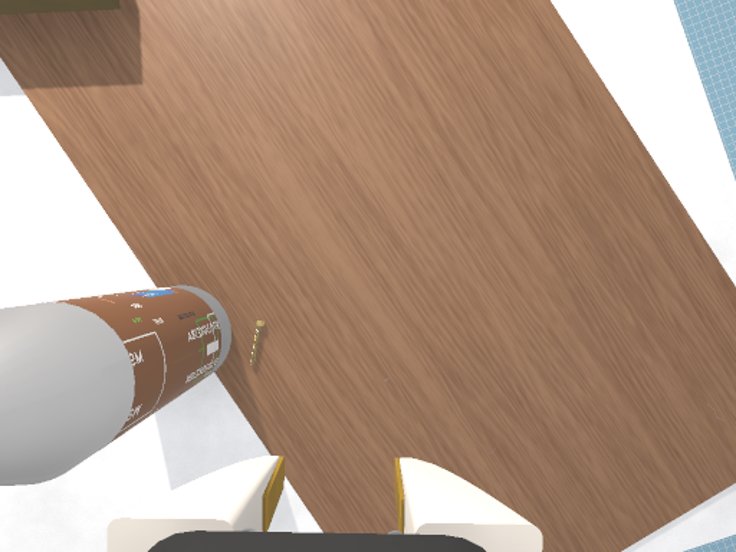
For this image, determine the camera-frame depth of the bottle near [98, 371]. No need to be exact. 0.13 m
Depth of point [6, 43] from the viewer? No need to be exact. 0.24 m
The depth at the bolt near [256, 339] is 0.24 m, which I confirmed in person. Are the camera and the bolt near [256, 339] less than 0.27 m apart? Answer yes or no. yes
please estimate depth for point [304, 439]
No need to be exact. 0.25 m
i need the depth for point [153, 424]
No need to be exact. 0.25 m
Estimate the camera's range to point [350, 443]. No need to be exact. 0.24 m
